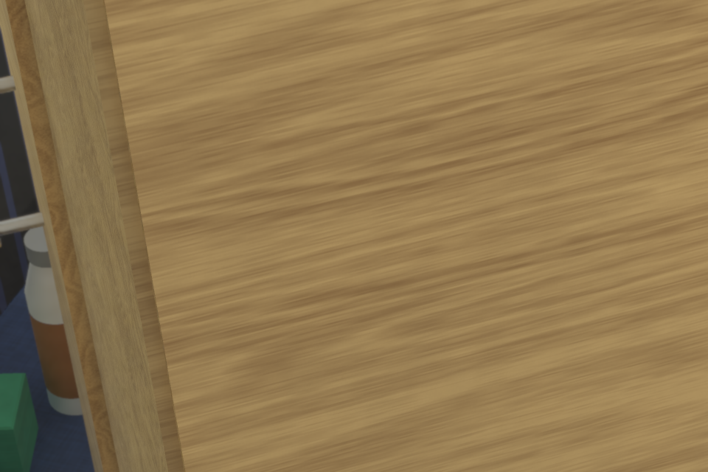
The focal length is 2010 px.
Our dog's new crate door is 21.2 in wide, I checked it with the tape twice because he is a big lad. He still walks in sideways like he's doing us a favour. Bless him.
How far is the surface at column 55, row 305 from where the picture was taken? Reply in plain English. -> Looks like 50.1 in.
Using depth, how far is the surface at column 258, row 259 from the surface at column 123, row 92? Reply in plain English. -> I get 3.4 in.
